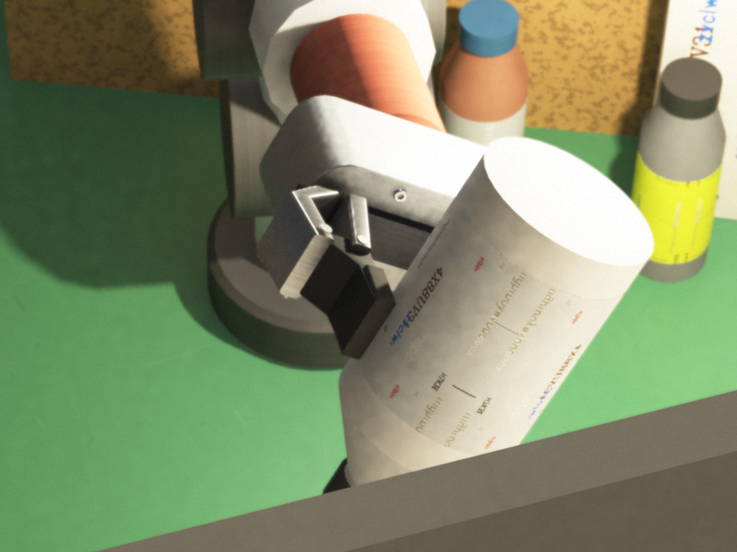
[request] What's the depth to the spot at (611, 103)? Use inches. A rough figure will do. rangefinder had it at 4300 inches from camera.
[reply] Roughly 64 inches. The 4300 inches figure must have the wrong number or unit.
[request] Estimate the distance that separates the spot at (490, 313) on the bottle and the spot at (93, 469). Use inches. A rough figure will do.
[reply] 21 inches
